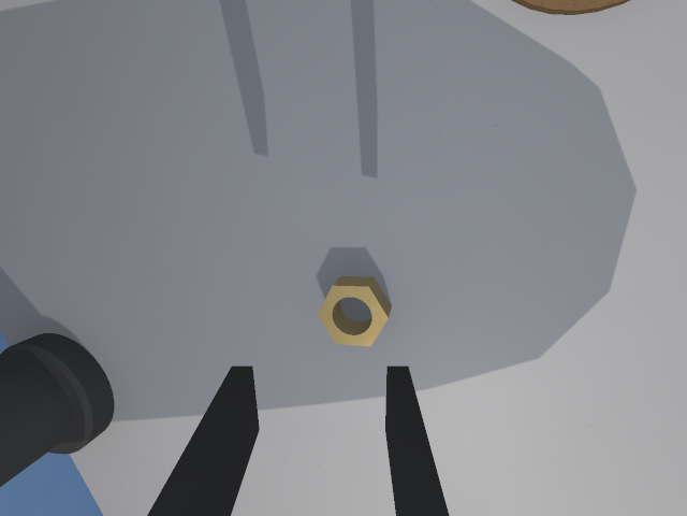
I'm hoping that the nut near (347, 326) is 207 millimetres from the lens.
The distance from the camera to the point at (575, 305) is 159 millimetres.
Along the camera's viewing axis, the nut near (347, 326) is 180 millimetres out.
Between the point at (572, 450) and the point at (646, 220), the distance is 122 millimetres.
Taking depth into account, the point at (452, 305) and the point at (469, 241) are 35 millimetres apart.
